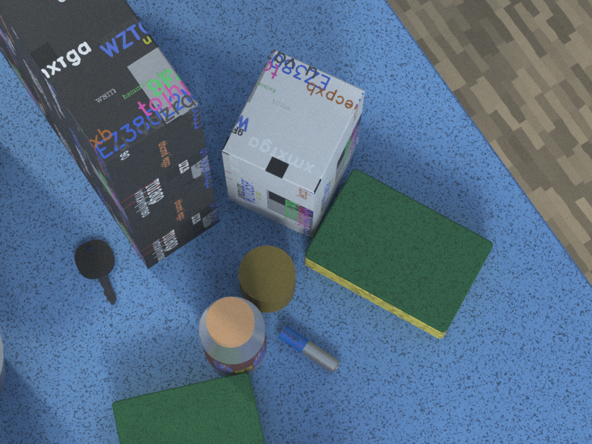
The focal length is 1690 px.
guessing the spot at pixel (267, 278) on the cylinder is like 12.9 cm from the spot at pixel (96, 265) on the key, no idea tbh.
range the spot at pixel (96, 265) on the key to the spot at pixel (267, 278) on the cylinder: 12.5 cm.
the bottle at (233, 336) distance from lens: 104.8 cm.
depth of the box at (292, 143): 105.2 cm.
